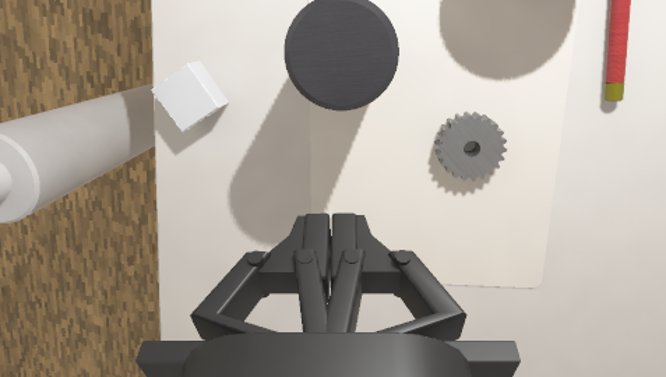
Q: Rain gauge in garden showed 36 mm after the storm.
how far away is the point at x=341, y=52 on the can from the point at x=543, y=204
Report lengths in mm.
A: 250
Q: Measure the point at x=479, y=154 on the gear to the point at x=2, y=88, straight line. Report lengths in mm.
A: 1403
